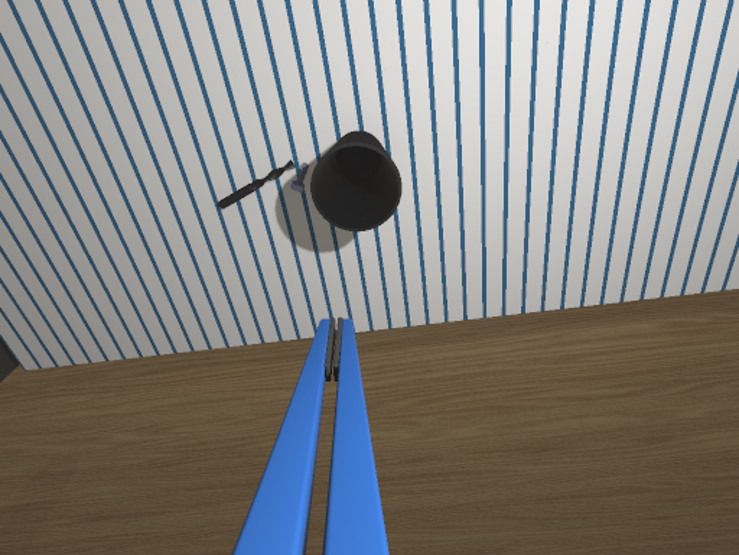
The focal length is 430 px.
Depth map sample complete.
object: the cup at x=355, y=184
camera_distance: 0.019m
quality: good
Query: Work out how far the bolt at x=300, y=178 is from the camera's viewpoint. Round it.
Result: 0.47m
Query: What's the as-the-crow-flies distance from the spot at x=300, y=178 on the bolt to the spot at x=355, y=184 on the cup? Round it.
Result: 0.06m
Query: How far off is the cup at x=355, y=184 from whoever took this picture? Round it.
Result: I think there's been a mix-up: it looks like 0.47m, not 0.019m.
